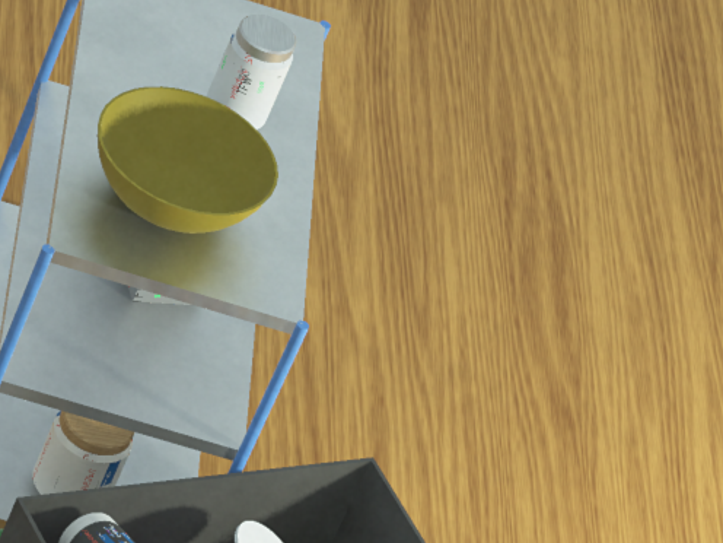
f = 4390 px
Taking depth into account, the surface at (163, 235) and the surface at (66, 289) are 0.7 ft apart.
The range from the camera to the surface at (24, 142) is 15.6 ft.
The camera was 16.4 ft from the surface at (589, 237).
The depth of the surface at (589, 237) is 16.4 ft.
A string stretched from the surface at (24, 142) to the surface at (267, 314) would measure 2.4 ft.
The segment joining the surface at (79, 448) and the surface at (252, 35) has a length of 1.4 ft.
